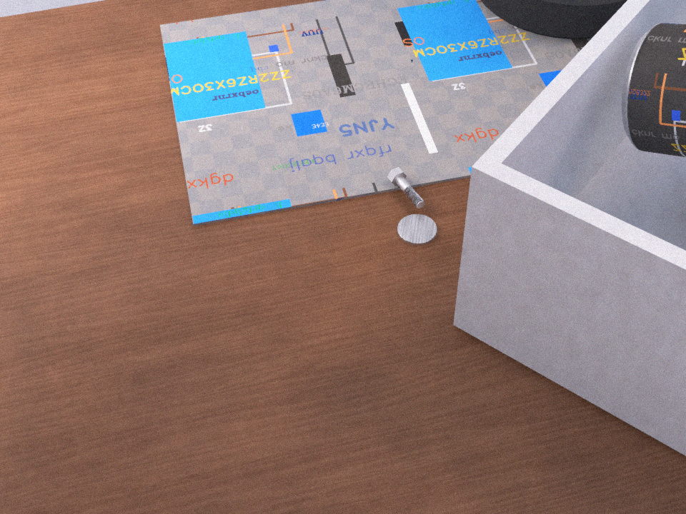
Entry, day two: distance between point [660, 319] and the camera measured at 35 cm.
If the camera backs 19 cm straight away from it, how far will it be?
54 cm

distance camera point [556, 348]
around 40.1 cm

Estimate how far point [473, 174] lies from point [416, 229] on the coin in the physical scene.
around 11.6 cm

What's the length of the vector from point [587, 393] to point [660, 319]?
around 6.9 cm

